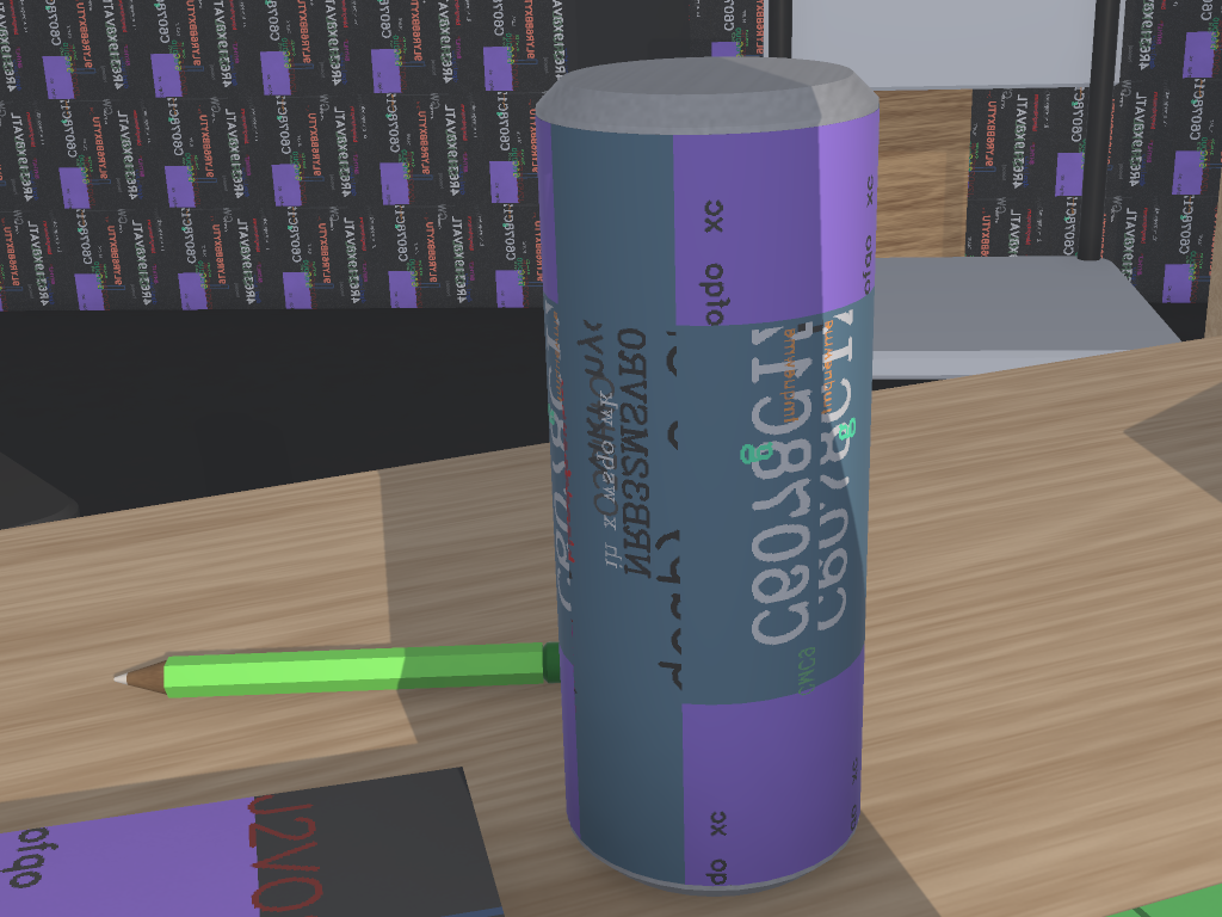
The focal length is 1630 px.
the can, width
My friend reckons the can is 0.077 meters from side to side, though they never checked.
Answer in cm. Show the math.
Distance from the camera: about 26.2 cm
Opposite edges: (551, 476), (869, 476)
Size in pixels = 869 - 551 = 318 px
Real size = distance from the camera * size in pixels / focal length = 26.2 * 318 / 1630 = 5.1 cm
